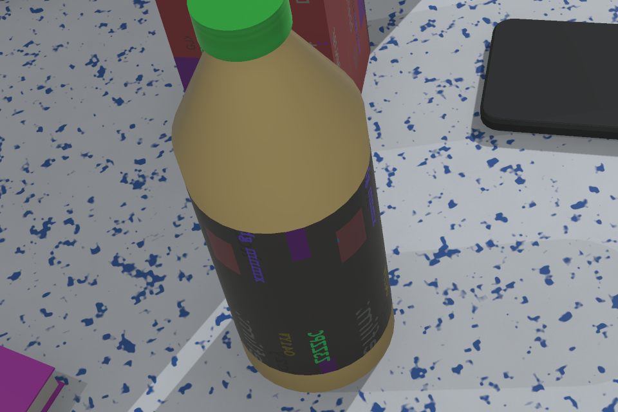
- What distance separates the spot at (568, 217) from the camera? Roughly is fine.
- 50 centimetres
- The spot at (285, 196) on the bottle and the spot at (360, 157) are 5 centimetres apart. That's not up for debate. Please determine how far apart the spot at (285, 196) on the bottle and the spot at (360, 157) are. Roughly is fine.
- 5 centimetres
